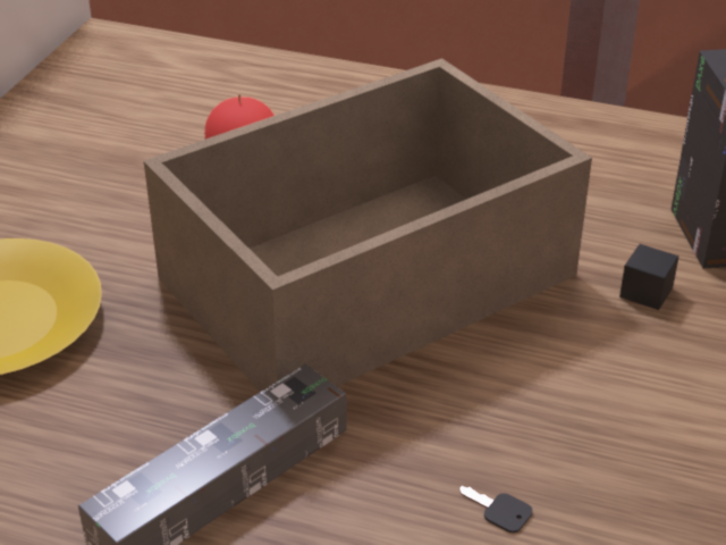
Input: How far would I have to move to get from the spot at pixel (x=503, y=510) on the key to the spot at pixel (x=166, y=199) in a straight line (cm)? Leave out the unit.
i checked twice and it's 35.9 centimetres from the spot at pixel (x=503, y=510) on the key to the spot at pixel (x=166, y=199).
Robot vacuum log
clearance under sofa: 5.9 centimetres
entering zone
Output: 35.9
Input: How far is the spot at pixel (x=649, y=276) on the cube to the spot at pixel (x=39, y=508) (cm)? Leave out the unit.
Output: 51.3
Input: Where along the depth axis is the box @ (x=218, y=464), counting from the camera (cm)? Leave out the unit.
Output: 86.6
